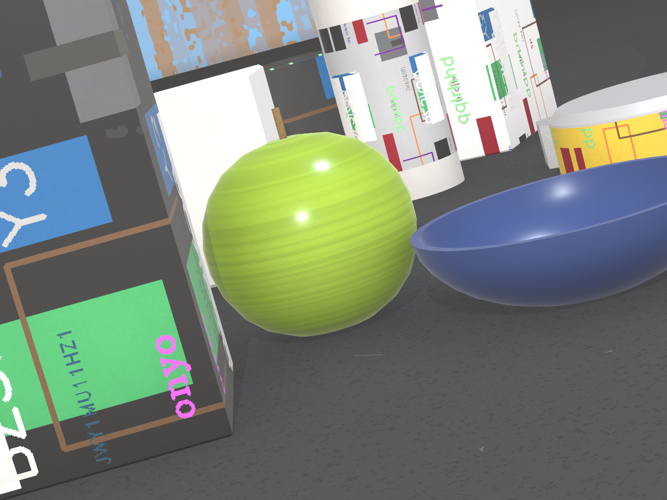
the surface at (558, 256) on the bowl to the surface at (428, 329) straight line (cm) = 6
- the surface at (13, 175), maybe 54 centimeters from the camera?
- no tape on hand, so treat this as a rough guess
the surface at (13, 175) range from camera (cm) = 38
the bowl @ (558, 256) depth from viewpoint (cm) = 40
